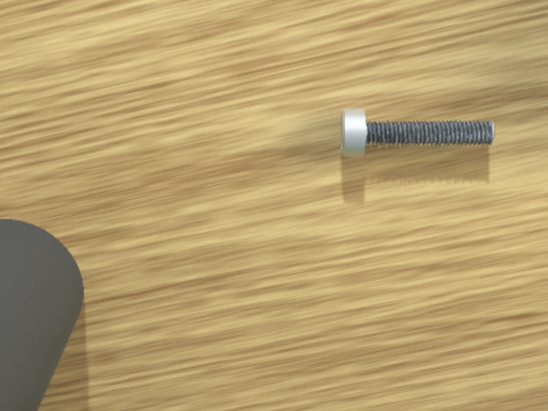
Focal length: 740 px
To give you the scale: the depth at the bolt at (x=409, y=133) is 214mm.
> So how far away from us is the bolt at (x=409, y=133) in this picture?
214mm
